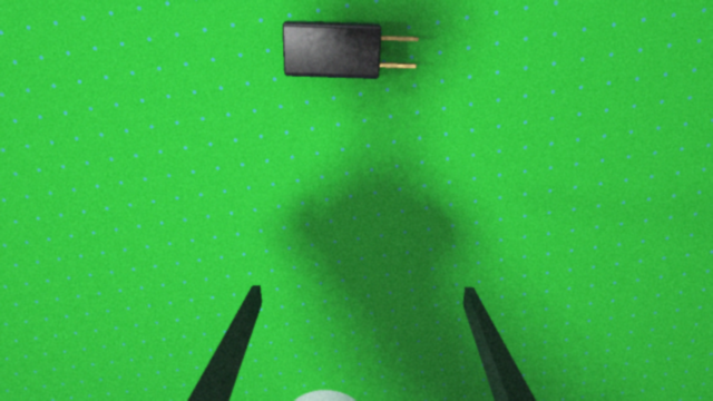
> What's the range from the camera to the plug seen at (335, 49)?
roughly 8.2 inches
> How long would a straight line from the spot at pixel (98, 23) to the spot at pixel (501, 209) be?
roughly 9.5 inches
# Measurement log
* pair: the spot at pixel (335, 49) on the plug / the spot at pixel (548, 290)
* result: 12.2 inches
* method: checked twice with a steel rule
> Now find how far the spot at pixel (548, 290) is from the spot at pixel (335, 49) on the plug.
12.2 inches
